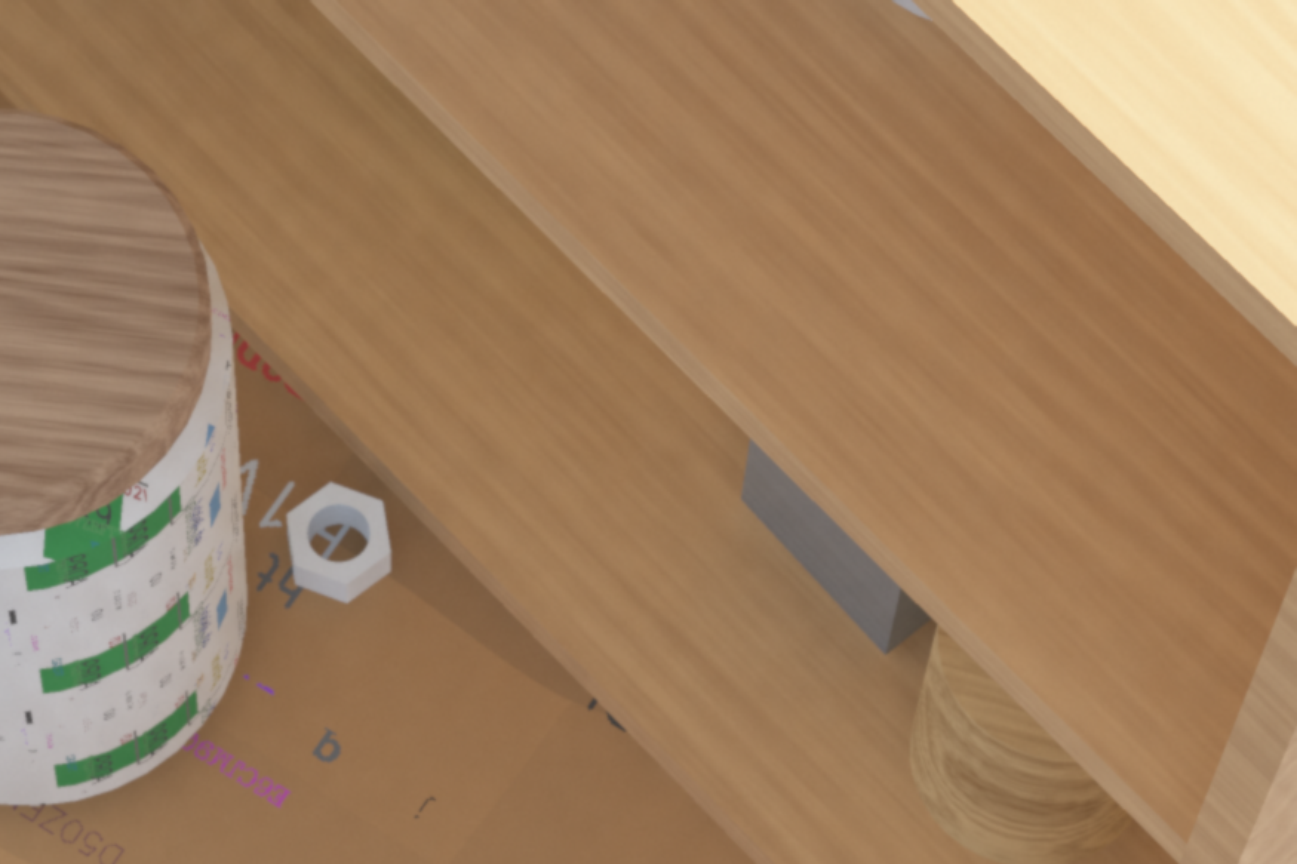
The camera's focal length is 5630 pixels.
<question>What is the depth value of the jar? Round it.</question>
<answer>97 cm</answer>
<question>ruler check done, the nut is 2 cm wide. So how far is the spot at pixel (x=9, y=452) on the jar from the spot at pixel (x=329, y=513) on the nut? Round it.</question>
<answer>16 cm</answer>
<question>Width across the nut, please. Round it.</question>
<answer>2 cm</answer>
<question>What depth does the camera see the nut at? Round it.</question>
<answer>116 cm</answer>
